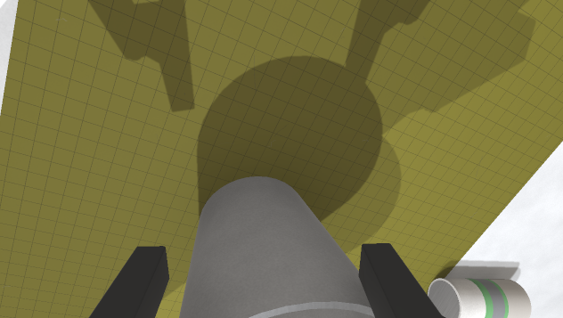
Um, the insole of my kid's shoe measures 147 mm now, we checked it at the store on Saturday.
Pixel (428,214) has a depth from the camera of 236 mm.
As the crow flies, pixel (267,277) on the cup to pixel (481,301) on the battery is 203 mm.
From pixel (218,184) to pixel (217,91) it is 53 mm.
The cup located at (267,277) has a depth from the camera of 116 mm.
